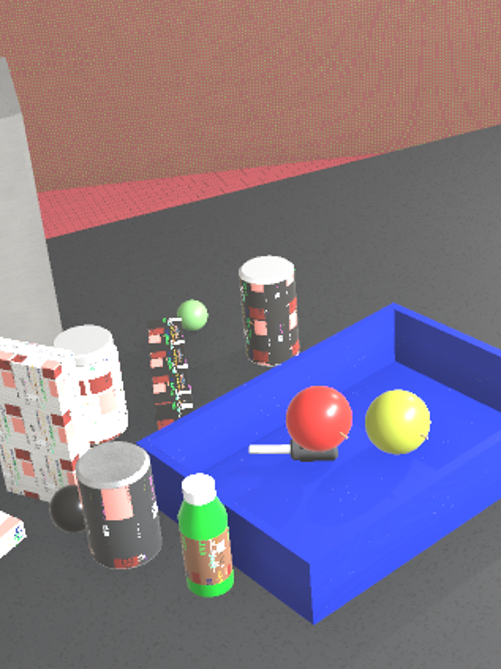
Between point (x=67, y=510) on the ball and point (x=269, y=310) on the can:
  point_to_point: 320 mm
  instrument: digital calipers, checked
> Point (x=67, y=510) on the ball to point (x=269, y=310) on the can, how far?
According to the information above, 320 mm.
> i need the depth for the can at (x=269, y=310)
Depth: 1258 mm.
